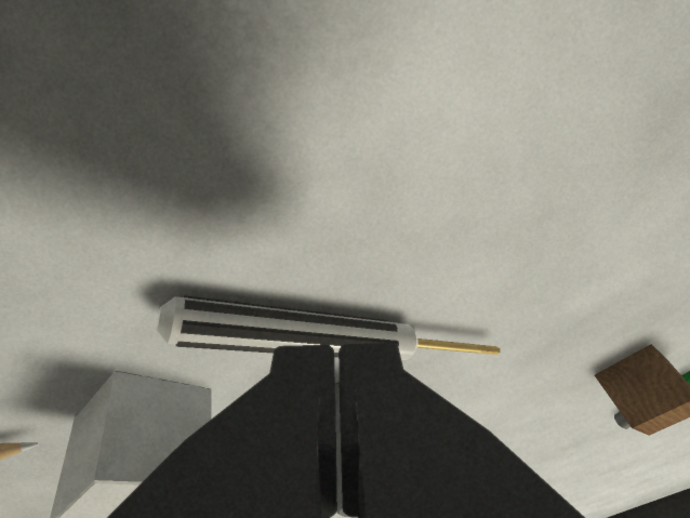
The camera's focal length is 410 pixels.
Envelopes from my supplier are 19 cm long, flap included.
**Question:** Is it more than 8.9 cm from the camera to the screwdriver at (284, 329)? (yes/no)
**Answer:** Yes.

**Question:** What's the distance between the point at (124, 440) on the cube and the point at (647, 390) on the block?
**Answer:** The direct distance between the point at (124, 440) on the cube and the point at (647, 390) on the block works out to 22.1 cm.

